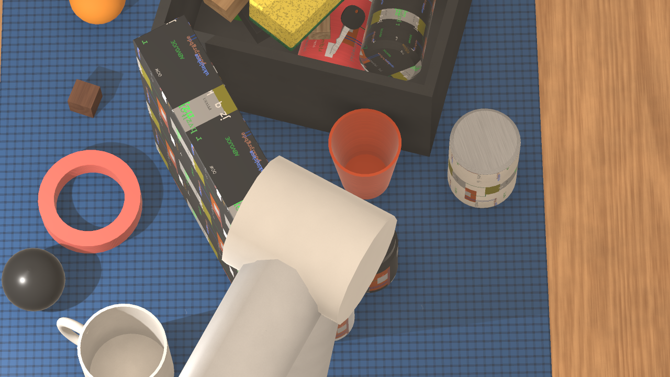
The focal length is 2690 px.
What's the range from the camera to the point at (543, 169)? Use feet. 12.3 ft.
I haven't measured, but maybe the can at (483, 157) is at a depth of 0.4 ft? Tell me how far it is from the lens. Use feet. 9.2 ft.
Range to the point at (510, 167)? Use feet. 9.2 ft.
